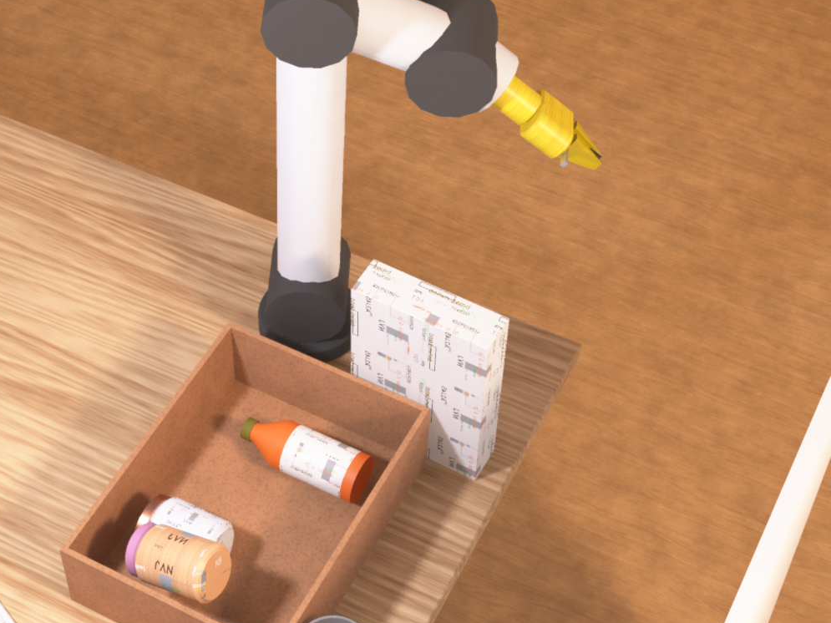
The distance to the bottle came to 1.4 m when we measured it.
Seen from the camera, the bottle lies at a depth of 1.4 m.
